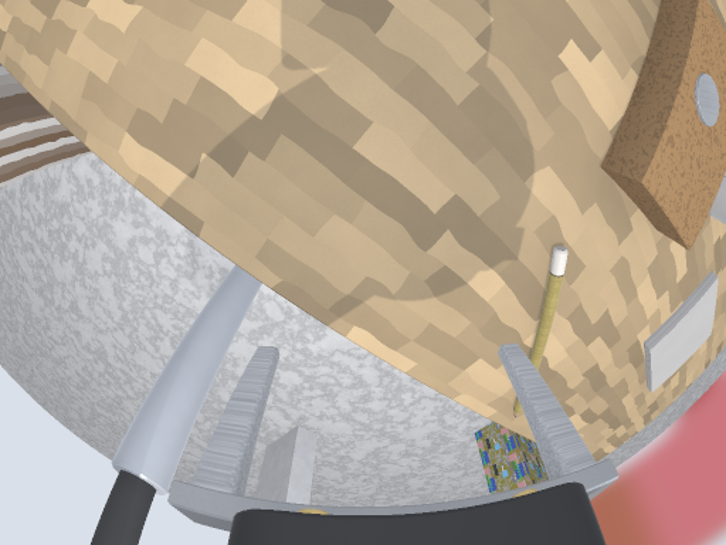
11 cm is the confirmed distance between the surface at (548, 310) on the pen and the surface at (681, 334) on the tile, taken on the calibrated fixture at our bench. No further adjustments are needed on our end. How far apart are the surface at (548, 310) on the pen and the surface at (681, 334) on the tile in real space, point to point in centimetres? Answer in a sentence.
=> A straight line from the surface at (548, 310) on the pen to the surface at (681, 334) on the tile would be 11 cm long.
